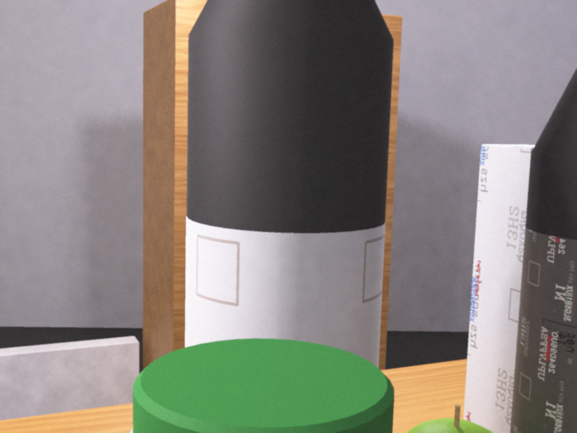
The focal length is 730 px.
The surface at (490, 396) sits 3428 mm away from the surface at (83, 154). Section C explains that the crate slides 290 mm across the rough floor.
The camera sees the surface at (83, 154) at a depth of 3713 mm.
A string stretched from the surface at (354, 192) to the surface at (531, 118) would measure 3727 mm.
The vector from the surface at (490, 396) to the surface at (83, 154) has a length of 3428 mm.
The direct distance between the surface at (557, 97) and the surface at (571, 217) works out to 3708 mm.
